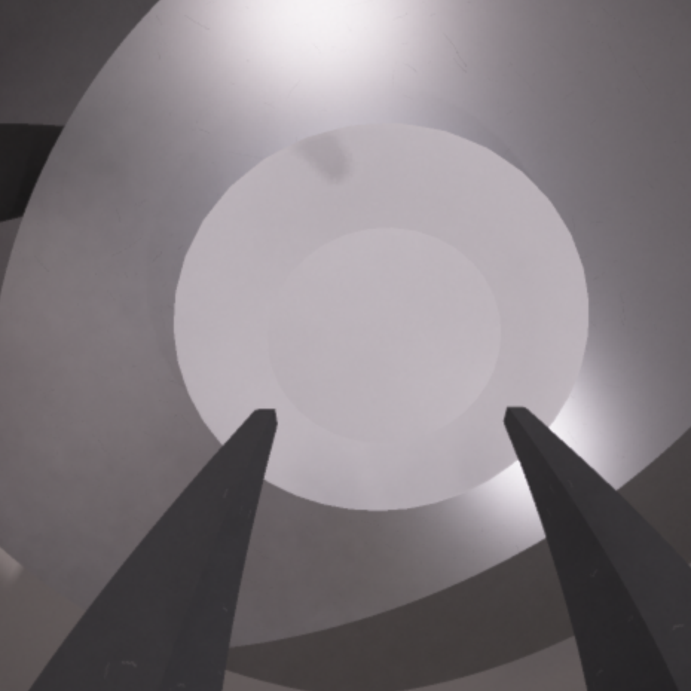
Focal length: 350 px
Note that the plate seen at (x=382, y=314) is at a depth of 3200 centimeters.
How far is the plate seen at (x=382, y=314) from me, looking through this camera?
It looks closer to 19.1 centimeters, so I'd double-check that 3200 centimeters.
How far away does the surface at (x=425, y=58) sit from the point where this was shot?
13.4 centimeters
